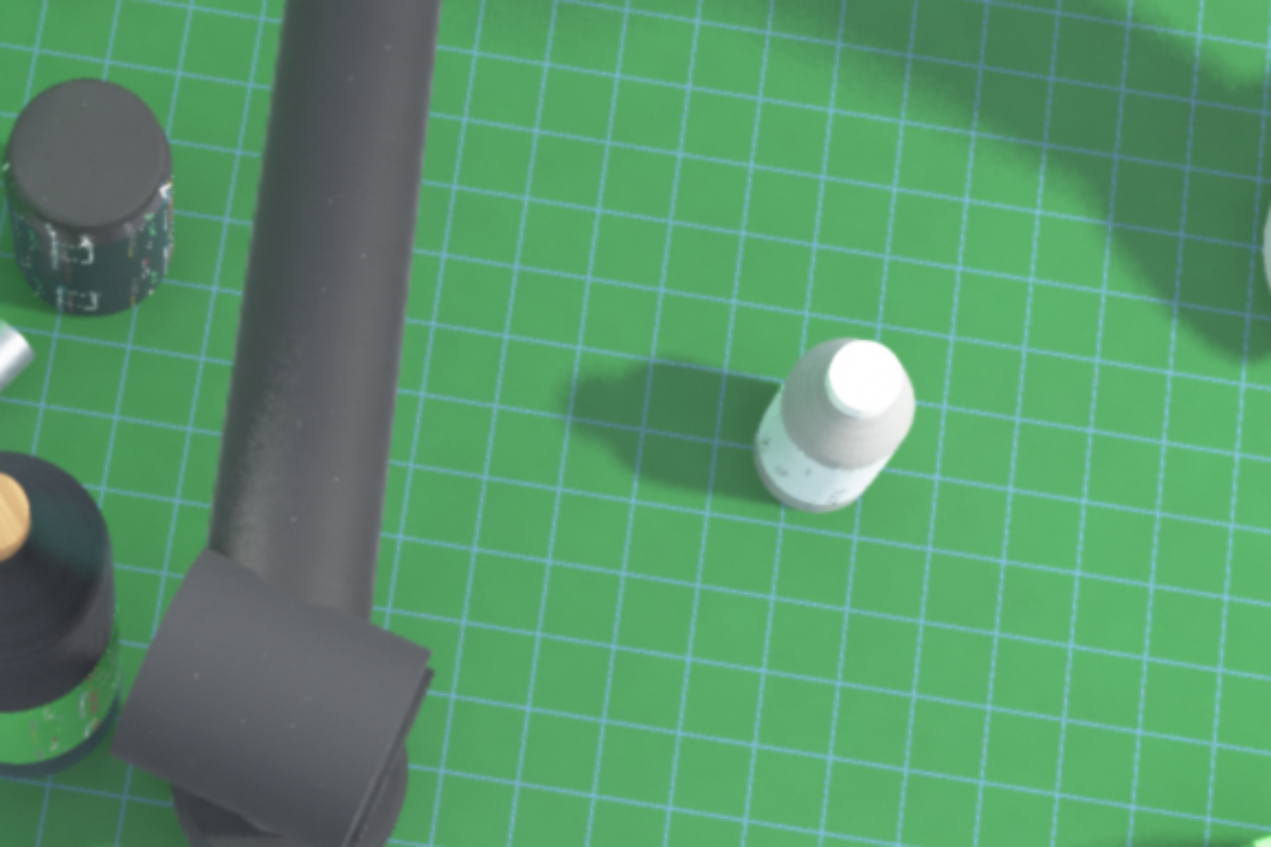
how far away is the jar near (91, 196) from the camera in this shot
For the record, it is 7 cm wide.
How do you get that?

True span = 7.0 cm, as given
Edges: (7, 197), (172, 197)
Apparent span = 172 - 7 = 165 px
Focal length ≈ 3490 px
Distance from the camera = focal length × true span / apparent span = 3490 × 7.0 / 165 = 148.1 cm
